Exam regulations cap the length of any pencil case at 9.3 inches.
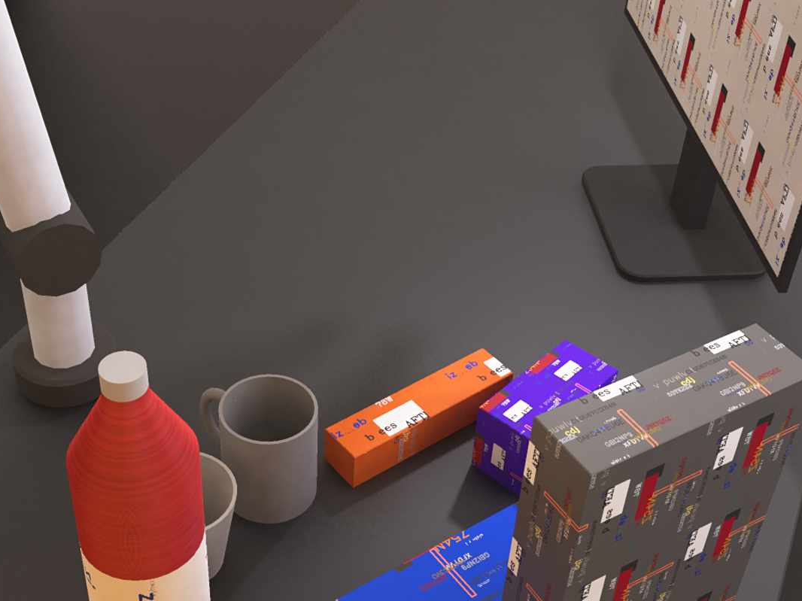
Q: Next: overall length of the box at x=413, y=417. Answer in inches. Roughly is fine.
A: approx. 8 inches
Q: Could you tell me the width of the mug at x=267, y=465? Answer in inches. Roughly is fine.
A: approx. 3 inches
